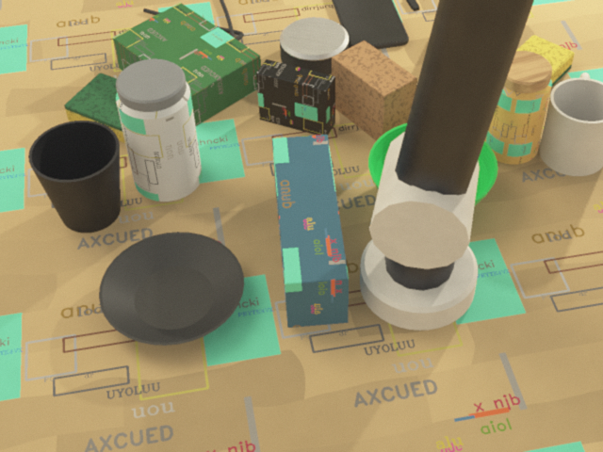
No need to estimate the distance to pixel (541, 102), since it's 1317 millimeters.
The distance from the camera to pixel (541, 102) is 1317 millimeters.
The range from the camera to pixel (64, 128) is 1316 millimeters.
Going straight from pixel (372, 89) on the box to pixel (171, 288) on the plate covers 410 millimeters.
